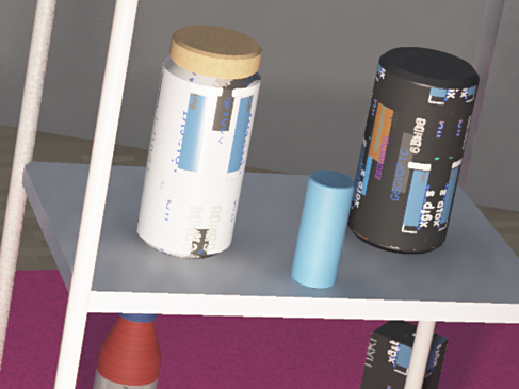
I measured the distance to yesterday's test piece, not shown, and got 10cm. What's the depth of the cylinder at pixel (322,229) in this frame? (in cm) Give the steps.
Actual size ≈ 2.7 cm
Endpoints: (300, 225), (344, 233)
Size in pixels = √((344 - 300)² + (233 - 225)²) = 45 px
Focal length ≈ 2380 px
Distance = focal length · actual size / size in pixels = 2380 · 2.7 / 45 = 142.8 cm
